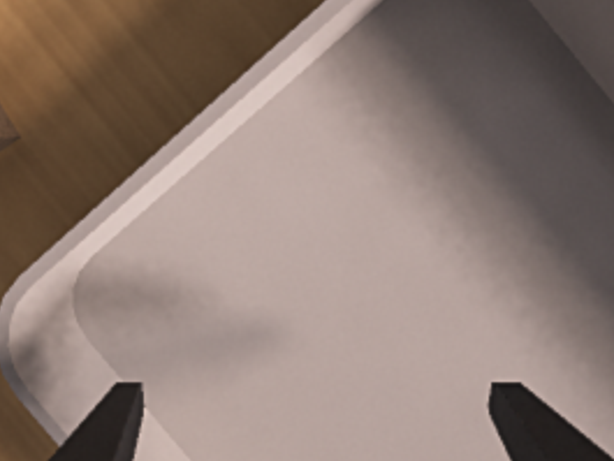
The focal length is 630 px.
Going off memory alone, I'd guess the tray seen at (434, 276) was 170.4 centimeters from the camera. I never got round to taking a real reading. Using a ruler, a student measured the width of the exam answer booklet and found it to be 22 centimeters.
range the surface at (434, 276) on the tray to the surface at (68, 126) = 9 centimeters
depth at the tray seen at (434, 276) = 14.1 centimeters
